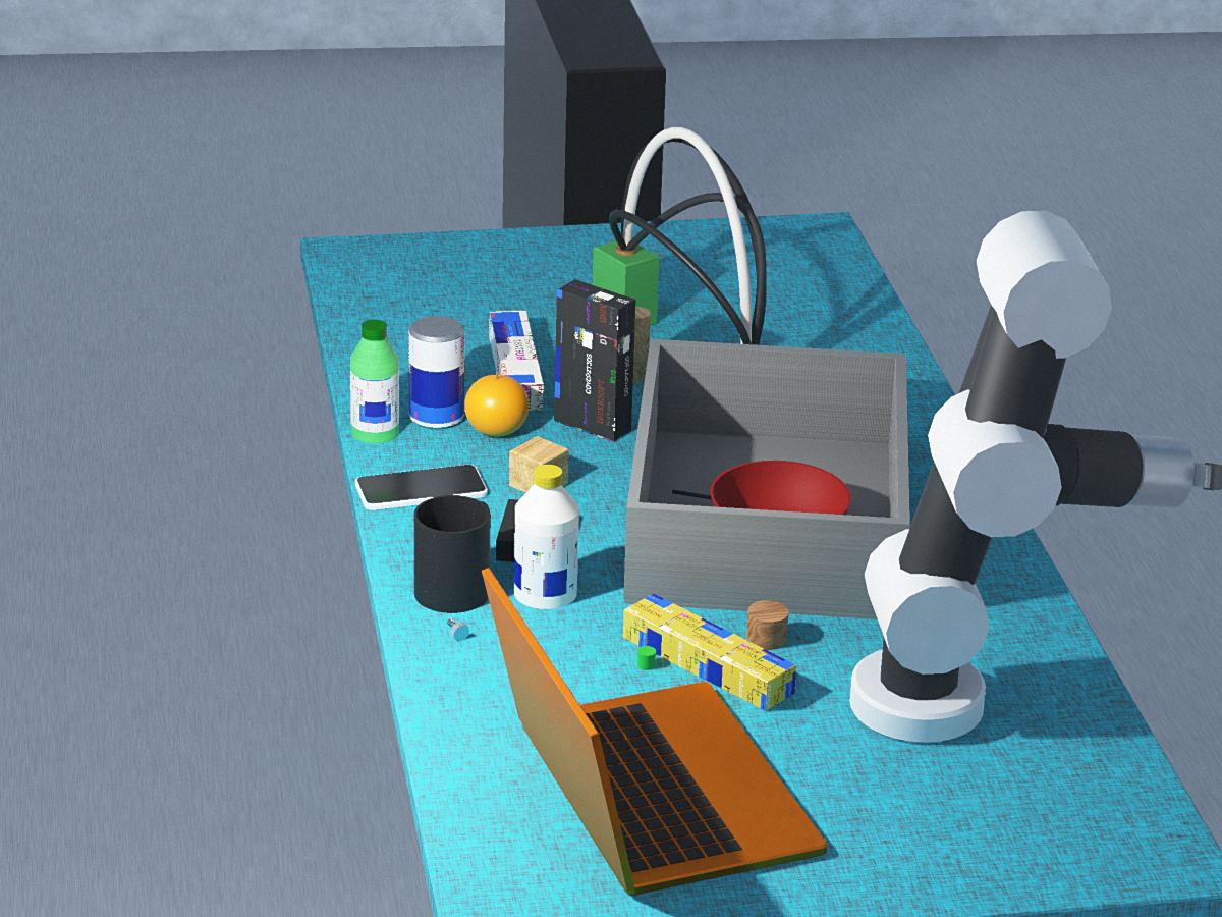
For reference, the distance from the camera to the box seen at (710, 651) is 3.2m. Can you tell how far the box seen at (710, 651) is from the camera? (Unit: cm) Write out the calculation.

Depth = 320.0 cm (from the question)
Answer: 320.0 cm
